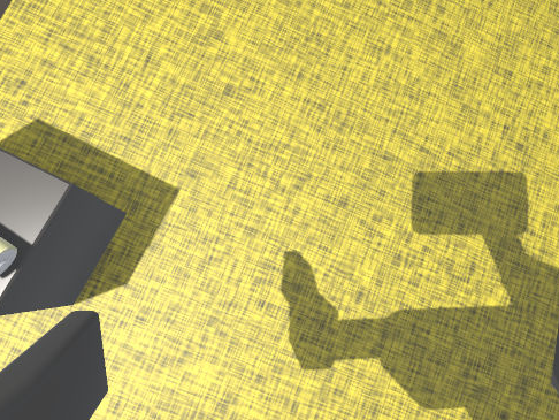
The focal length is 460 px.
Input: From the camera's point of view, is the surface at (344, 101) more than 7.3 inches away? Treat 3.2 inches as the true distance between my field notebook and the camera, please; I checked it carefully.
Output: yes
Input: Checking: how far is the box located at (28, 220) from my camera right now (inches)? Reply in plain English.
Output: Measured from the camera, the box located at (28, 220) is 6.9 inches away.
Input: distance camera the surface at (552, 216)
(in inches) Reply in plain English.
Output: Relative to the camera, the surface at (552, 216) sits at a depth of 10.8 inches.
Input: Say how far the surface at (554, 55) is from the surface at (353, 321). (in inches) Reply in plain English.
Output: The 3D distance between the surface at (554, 55) and the surface at (353, 321) comes to 8.6 inches.
